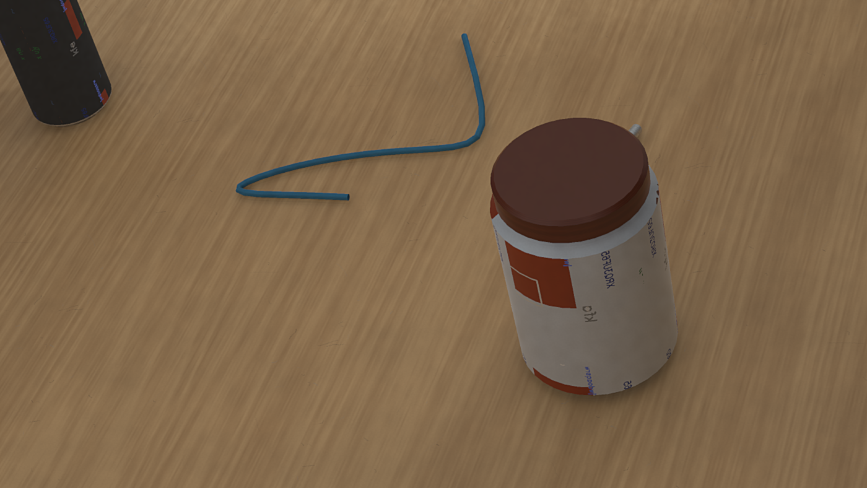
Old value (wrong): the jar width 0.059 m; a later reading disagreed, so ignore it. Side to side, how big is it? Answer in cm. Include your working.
Depth ≈ 87.0 cm
Endpoints: (504, 274), (665, 238)
Apparent span = √((665 - 504)² + (274 - 238)²) = 165 px
Focal length ≈ 1810 px
Real span = depth × apparent span / focal length = 87.0 × 165 / 1810 = 7.9 cm
